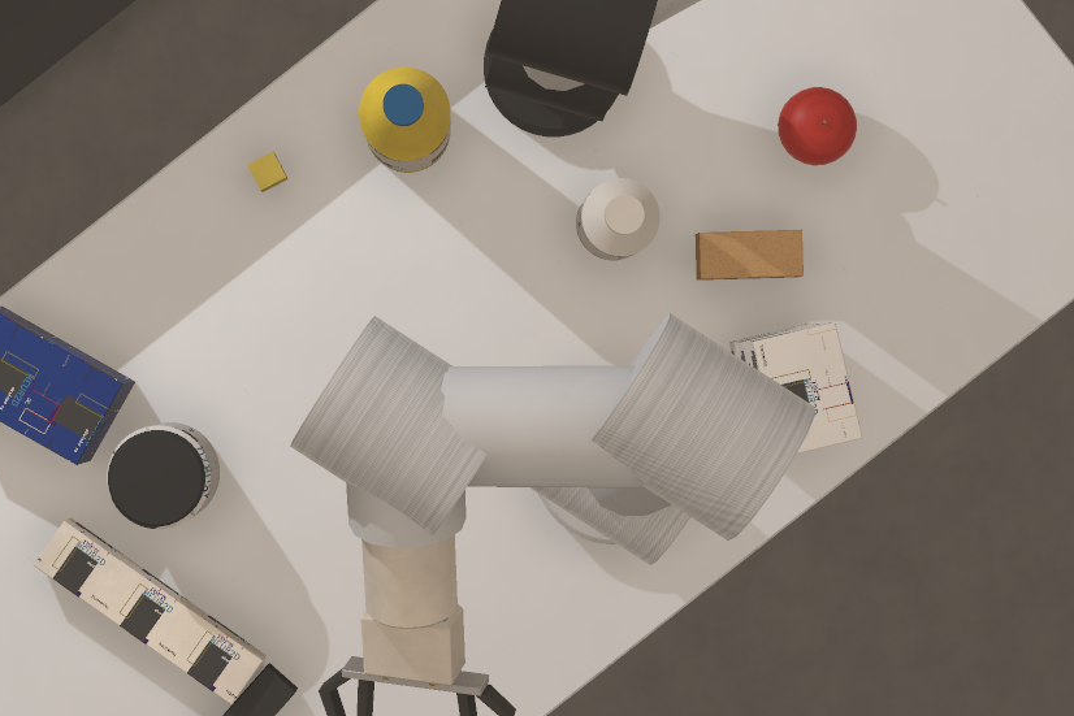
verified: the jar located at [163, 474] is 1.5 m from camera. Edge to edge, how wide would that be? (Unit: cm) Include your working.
Depth = 150.0 cm (your figure)
Edge pixels: (109, 493), (218, 457)
Span in the image = sqrt((218 - 109)**2 + (493 - 457)**2) = 115 px
Focal length ~ 2420 px
Real span = depth * span in the image / focal length = 150.0 * 115 / 2420 = 7.1 cm
